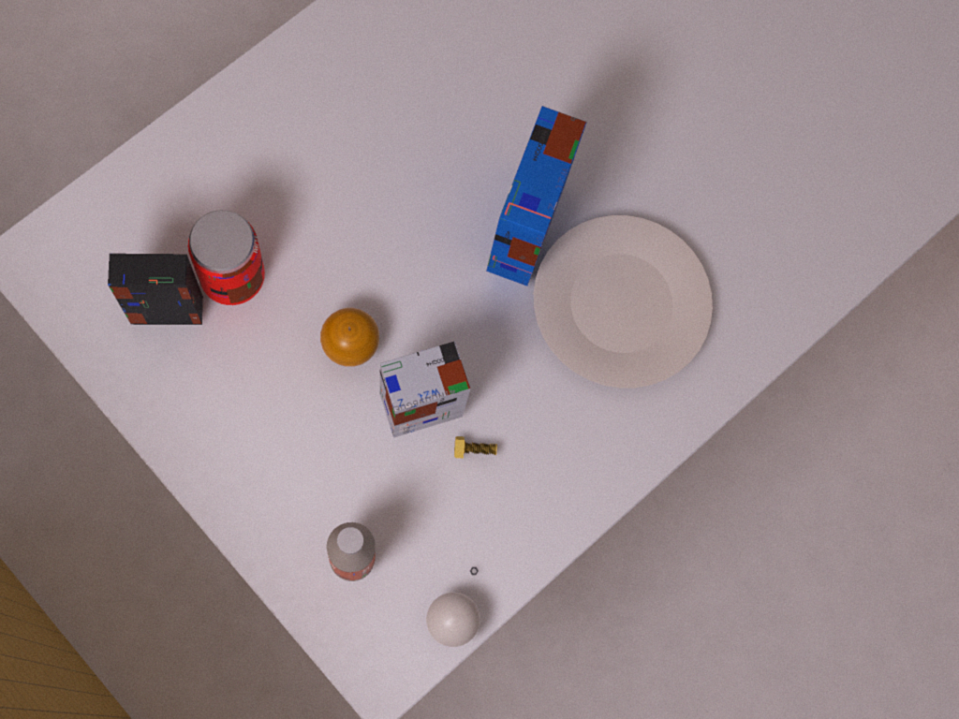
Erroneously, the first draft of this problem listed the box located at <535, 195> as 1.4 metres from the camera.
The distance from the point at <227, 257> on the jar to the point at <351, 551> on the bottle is 0.4 metres.
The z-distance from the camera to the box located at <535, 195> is 1.76 metres.
